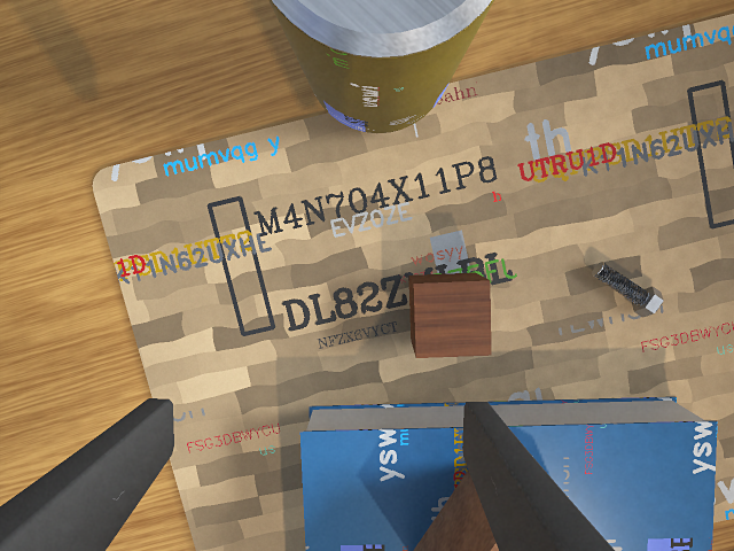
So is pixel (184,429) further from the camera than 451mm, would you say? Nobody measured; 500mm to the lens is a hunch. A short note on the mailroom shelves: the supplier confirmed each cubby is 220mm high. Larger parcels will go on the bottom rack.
No
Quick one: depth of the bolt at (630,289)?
240mm
